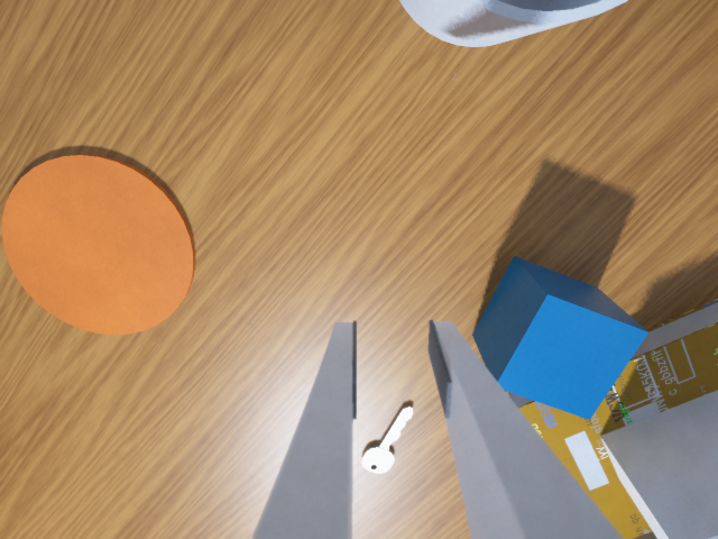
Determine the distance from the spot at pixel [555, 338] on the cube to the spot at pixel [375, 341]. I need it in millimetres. approx. 97 mm
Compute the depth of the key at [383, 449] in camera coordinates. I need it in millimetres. approx. 295 mm
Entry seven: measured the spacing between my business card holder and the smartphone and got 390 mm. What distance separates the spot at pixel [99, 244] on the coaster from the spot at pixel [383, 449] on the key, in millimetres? approx. 196 mm
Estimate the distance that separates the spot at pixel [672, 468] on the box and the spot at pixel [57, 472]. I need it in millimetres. approx. 350 mm
